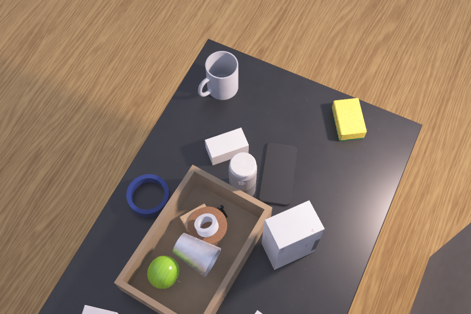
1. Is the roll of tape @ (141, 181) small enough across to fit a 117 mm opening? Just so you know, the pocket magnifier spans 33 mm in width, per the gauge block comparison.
Yes
